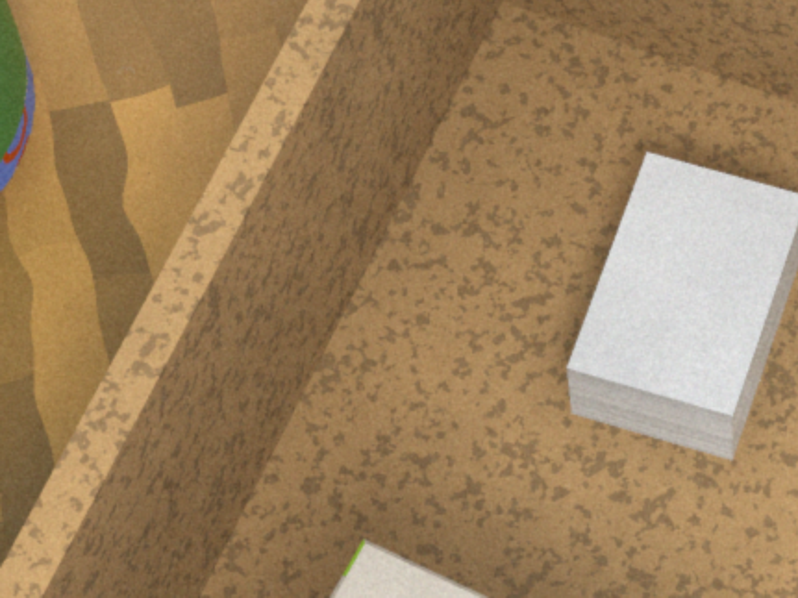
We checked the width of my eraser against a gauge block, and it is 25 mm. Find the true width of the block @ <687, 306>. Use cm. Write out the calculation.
Distance from the camera ≈ 56.6 cm
Endpoints: (602, 275), (774, 333)
Size in pixels = √((774 - 602)² + (333 - 275)²) = 182 px
Focal length ≈ 3230 px
True size = distance from the camera × size in pixels / focal length = 56.6 × 182 / 3230 = 3.2 cm
